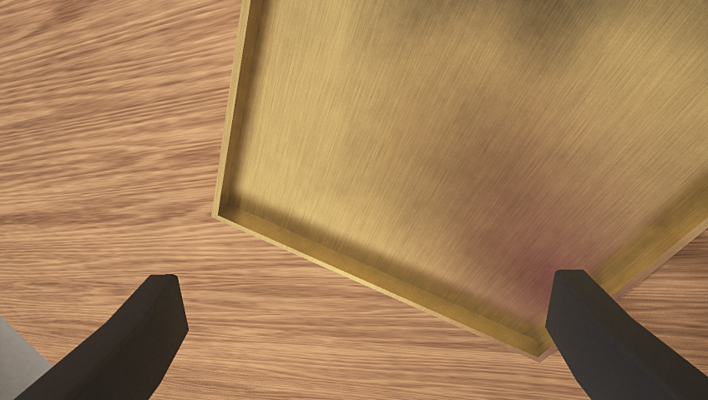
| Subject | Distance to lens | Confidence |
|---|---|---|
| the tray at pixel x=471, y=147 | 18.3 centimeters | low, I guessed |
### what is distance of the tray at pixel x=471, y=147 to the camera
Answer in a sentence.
I'd estimate 23 centimeters.

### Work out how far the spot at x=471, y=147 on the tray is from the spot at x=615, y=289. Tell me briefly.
Estimated: 11.3 centimeters.

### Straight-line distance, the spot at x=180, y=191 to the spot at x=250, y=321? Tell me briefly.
approx 13.8 centimeters

